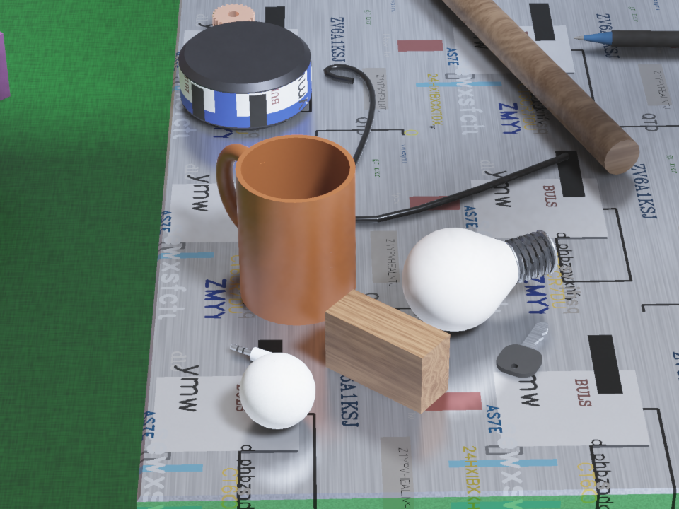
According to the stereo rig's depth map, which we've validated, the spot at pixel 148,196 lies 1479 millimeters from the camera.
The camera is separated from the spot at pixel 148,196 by 1479 millimeters.
